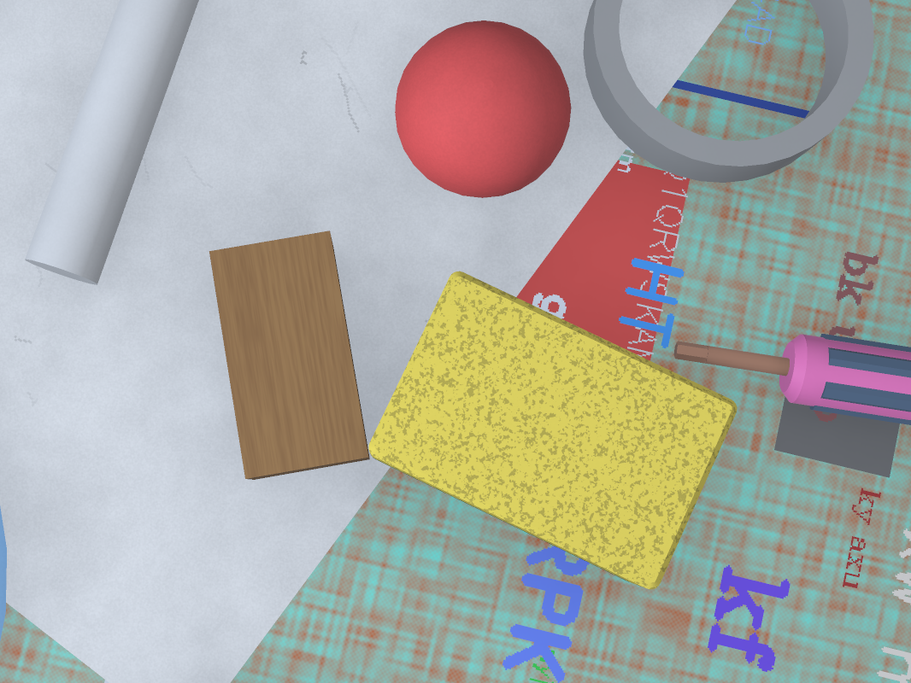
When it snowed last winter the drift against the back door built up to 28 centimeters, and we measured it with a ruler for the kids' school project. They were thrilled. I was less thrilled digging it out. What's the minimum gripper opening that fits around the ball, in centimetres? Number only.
5.5
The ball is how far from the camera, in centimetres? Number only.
42.1
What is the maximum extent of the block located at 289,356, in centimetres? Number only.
7.4
